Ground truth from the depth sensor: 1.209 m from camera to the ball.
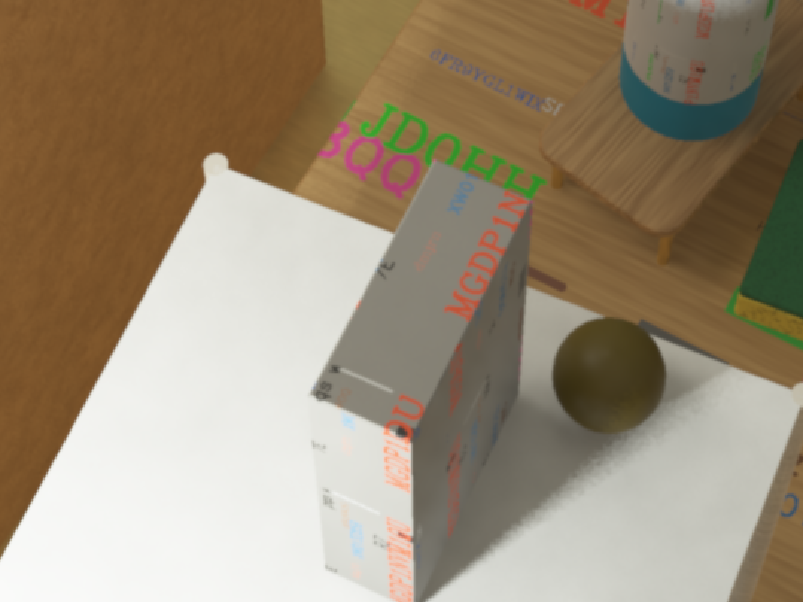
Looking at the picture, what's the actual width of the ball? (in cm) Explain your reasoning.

Depth ≈ 120.9 cm (given)
Endpoints: (568, 334), (649, 415)
Size in pixels = √((649 − 568)² + (415 − 334)²) = 115 px
Focal length ≈ 2510 px
Physical size = depth × size in pixels ÷ focal length = 120.9 × 115 ÷ 2510 = 5.5 cm
